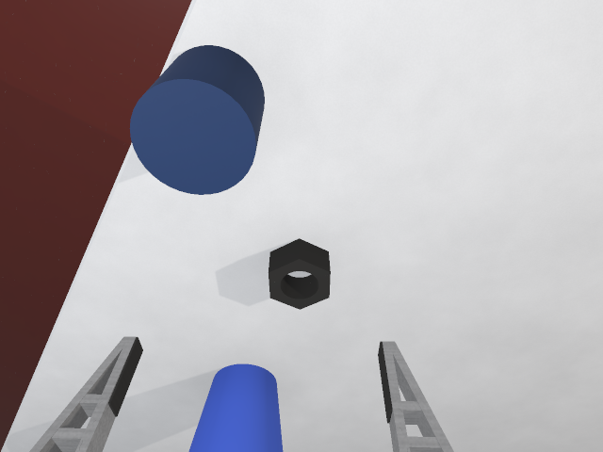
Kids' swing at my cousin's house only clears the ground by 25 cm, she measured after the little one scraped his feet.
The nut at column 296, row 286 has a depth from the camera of 27.9 cm.
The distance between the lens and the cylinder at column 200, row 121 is 16.5 cm.
